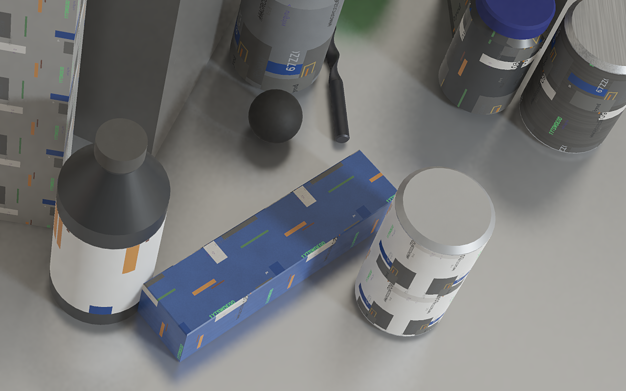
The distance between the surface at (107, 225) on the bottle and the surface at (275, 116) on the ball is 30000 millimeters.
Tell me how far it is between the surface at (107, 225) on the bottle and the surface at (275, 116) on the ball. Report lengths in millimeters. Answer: 30000 millimeters can't be right. It looks like about 213 millimeters.
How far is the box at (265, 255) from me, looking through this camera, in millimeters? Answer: 930 millimeters
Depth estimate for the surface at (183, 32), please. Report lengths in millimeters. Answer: 900 millimeters
